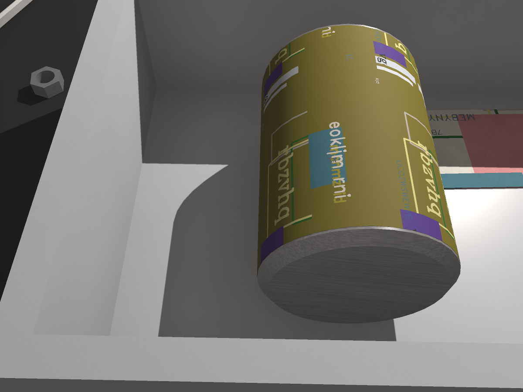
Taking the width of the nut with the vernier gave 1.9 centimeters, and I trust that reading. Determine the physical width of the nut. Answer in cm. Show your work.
Physical size = 1.9 cm (your figure)
Answer: 1.9 cm
